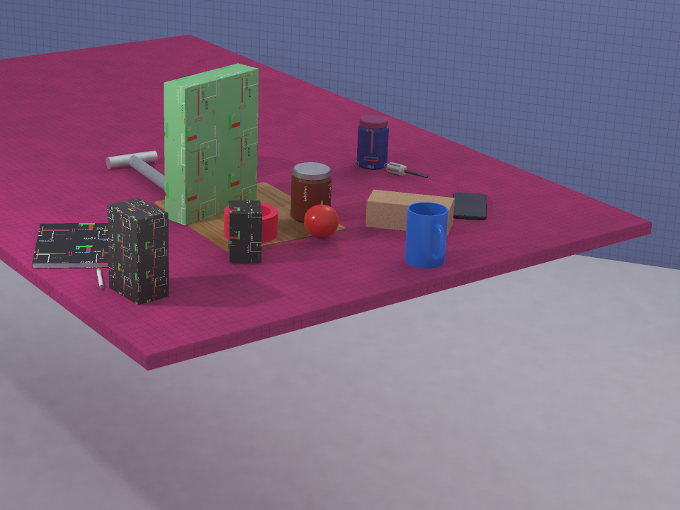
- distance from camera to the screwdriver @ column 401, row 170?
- about 10.7 feet
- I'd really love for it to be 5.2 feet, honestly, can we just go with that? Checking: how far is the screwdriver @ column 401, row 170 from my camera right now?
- about 10.7 feet
